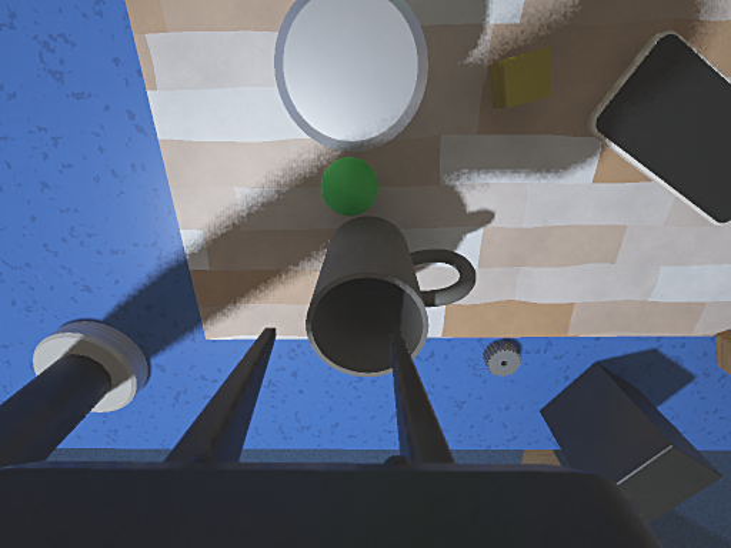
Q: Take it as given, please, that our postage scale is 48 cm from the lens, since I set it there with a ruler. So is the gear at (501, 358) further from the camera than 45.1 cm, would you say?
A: No.
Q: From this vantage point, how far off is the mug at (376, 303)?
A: 27.7 cm.
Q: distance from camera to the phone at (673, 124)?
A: 24 cm.
